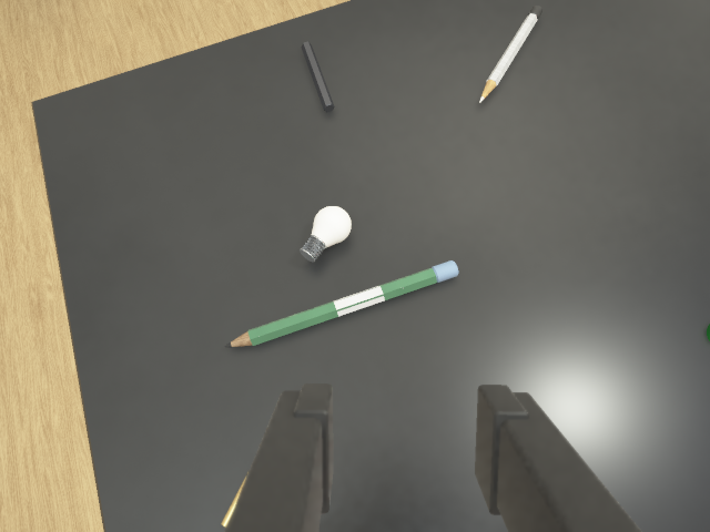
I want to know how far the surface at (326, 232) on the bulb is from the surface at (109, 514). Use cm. Straight line: 18.9 centimetres.
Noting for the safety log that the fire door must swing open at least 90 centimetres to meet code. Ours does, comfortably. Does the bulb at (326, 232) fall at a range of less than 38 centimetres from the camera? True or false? True
